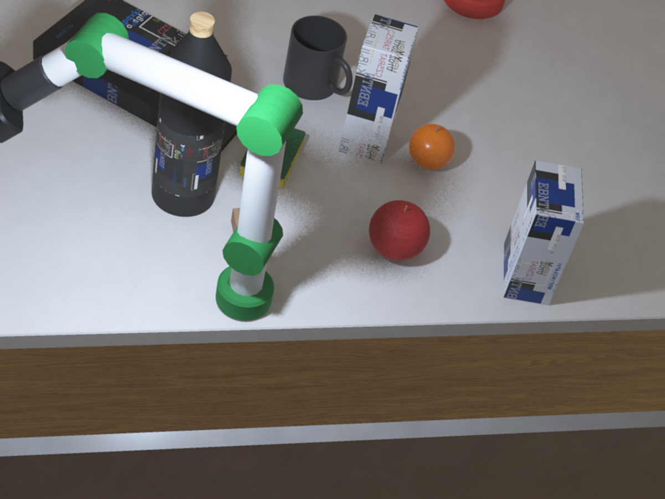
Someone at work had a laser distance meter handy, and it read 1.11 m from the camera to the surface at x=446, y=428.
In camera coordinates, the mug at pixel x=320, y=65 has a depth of 1.58 m.
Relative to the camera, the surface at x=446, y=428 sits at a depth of 1.11 m.
